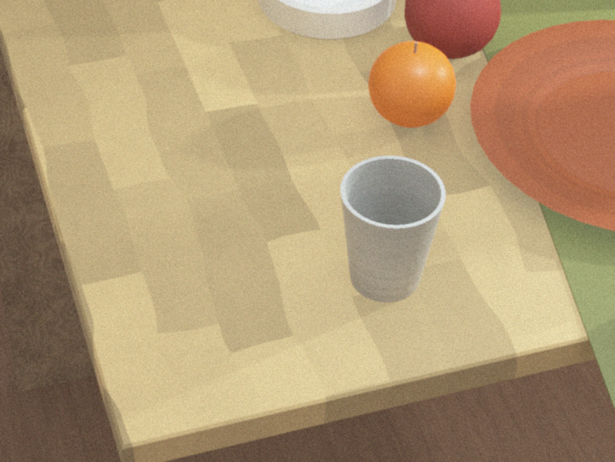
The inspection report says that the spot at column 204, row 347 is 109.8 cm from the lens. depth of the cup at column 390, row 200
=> about 113.8 cm
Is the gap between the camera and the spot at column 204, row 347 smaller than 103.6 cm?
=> no
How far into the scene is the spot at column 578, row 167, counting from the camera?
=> about 123.6 cm
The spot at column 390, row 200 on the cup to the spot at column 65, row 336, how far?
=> about 113 cm
